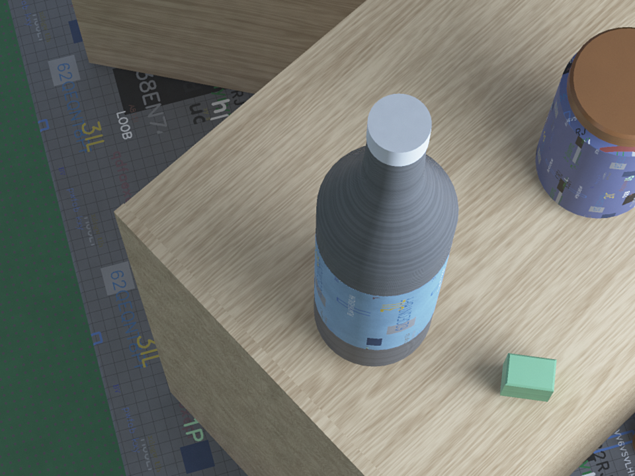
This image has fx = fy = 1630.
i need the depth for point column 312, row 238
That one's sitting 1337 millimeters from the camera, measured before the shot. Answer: That's given as 1337 millimeters.
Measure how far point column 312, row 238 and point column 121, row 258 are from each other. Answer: It comes to 683 millimeters.
